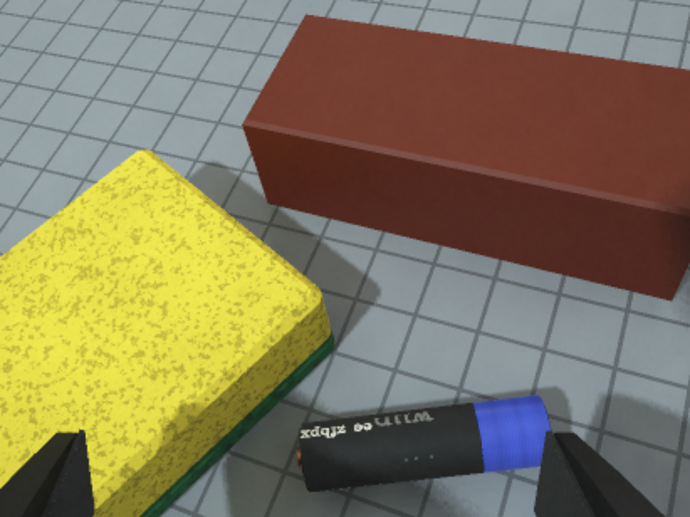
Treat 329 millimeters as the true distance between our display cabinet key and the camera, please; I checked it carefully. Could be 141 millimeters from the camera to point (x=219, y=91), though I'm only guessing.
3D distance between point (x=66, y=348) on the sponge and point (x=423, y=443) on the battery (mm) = 78
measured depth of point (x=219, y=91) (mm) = 236
